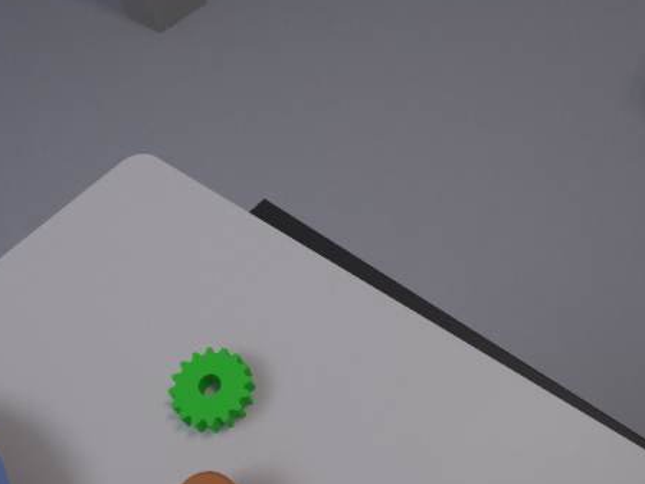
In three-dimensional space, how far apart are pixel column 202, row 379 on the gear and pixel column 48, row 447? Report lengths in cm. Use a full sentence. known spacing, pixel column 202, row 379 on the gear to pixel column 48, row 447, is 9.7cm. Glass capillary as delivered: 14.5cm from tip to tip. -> Taking depth into account, pixel column 202, row 379 on the gear and pixel column 48, row 447 are 9.7 cm apart.
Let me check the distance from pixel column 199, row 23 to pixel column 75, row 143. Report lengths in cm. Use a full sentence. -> In the real scene, pixel column 199, row 23 and pixel column 75, row 143 are separated by 82.5 cm, point to point.
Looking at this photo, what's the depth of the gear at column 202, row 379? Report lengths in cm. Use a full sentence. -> The gear at column 202, row 379 sits 29.9 cm from the camera.
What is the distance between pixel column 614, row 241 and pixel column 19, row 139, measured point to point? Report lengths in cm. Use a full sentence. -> A string stretched from pixel column 614, row 241 to pixel column 19, row 139 would measure 214.3 cm.
